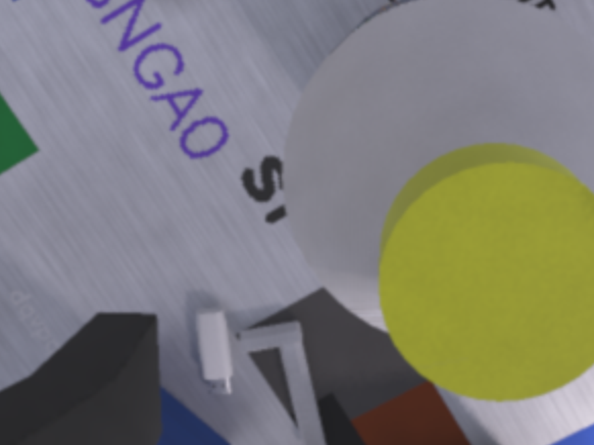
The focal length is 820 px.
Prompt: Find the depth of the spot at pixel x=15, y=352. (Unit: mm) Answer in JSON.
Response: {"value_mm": 319}

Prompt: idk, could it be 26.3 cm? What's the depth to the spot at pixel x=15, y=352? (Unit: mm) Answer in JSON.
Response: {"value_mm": 319}

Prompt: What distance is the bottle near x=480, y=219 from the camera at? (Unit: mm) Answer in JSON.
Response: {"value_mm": 94}

